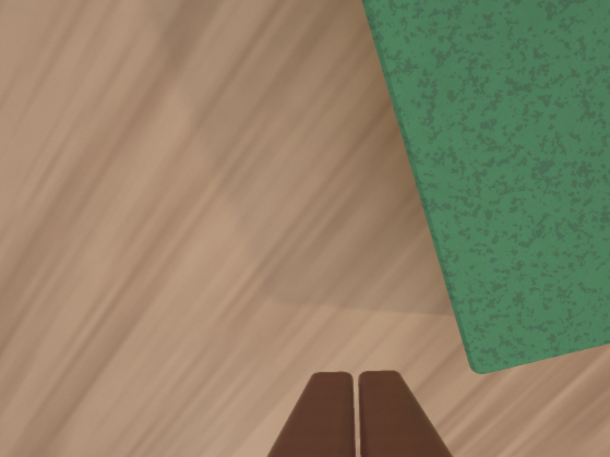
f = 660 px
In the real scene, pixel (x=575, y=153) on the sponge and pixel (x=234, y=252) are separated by 3.3 inches, point to point.
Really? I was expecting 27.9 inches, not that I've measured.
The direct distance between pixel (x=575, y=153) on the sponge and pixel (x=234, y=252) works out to 3.3 inches.
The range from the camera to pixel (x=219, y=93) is 5.9 inches.
